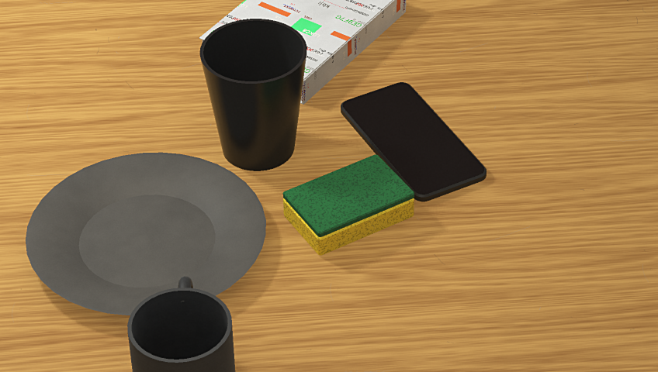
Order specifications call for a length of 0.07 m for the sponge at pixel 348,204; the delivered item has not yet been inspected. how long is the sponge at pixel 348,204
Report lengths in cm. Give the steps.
Distance from the camera ~ 157.1 cm
Opposite edges: (294, 227), (402, 181)
Span in pixels = sqrt((402 - 294)**2 + (227 - 181)**2) = 117 px
Focal length ~ 1880 px
Physical span = distance from the camera * span in pixels / focal length = 157.1 * 117 / 1880 = 9.8 cm
